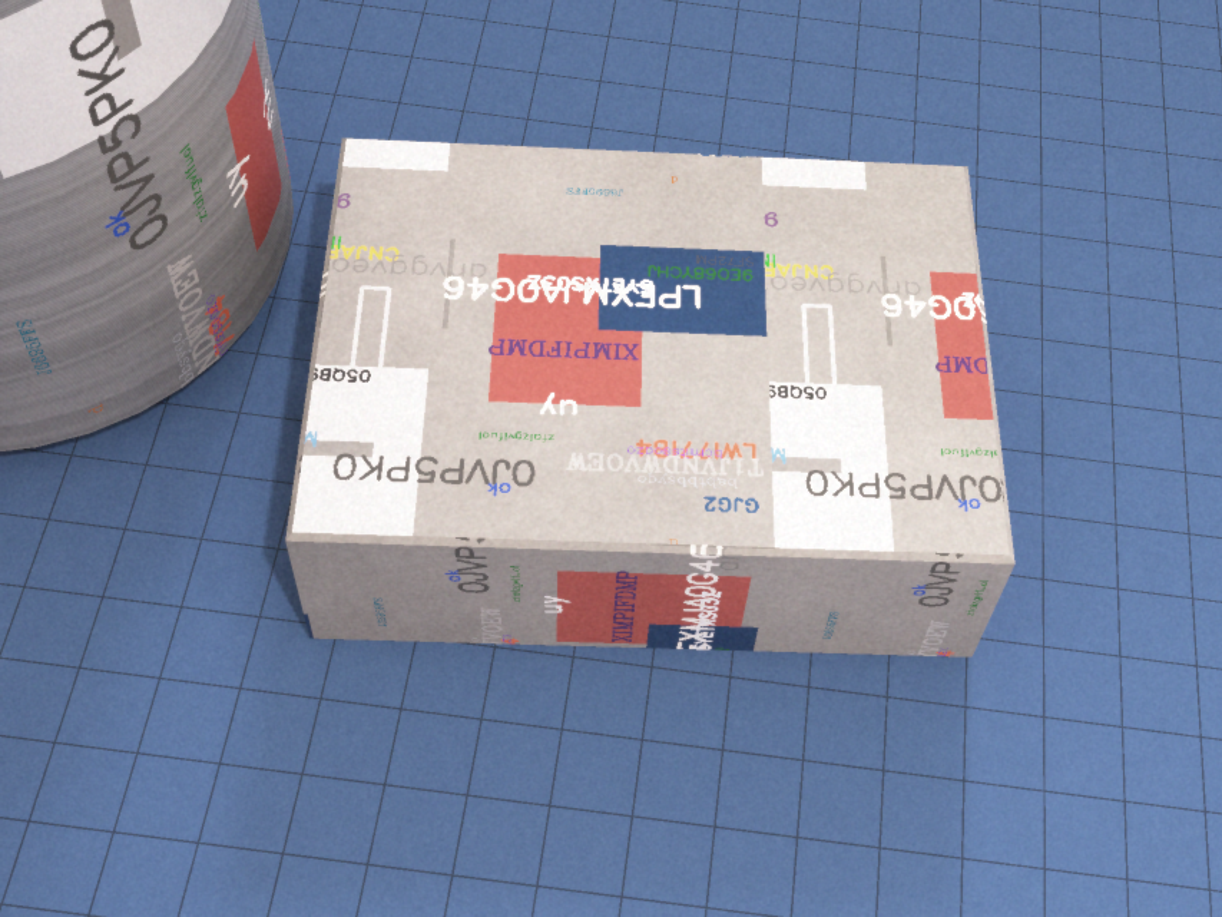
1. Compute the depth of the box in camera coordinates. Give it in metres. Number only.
0.22
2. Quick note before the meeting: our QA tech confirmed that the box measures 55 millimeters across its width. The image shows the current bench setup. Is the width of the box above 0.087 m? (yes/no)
no
